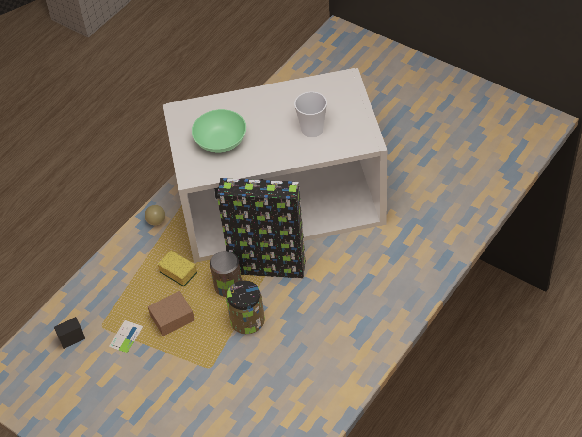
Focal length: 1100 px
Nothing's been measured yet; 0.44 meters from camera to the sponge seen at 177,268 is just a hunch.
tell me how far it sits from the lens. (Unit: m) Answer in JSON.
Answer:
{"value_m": 2.9}
